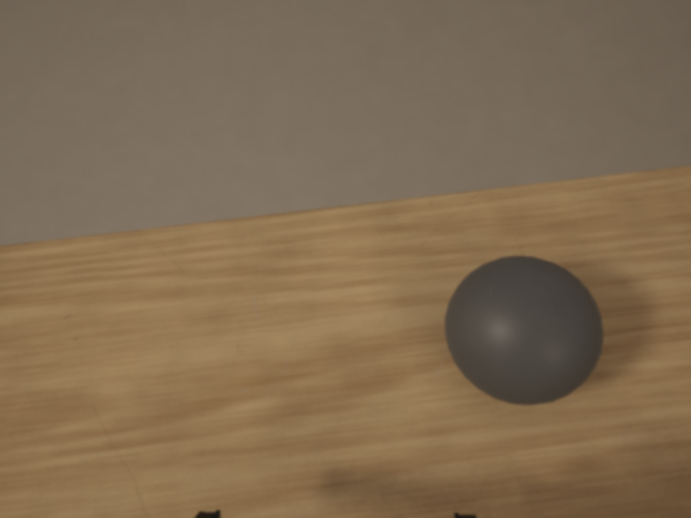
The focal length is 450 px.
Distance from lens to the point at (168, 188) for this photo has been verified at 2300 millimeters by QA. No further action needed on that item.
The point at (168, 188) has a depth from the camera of 2300 millimeters.
